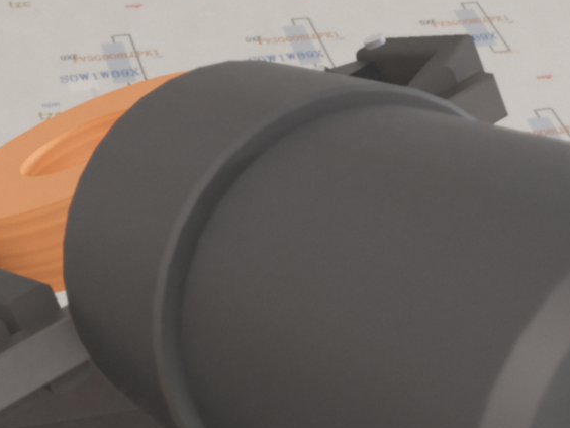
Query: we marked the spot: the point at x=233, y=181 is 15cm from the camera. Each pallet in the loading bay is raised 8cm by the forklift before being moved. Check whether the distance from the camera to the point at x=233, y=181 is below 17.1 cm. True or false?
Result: True
